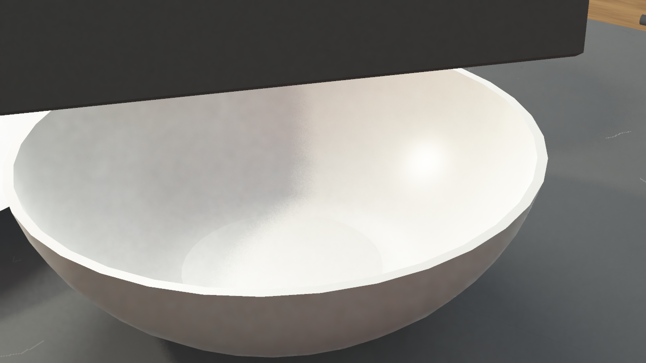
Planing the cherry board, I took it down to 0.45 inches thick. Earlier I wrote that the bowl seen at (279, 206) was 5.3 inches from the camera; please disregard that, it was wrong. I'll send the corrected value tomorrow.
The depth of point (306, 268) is 13.4 inches.
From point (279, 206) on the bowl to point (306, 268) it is 1.6 inches.
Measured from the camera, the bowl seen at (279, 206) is 14.7 inches away.
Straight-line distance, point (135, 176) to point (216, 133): 1.4 inches.
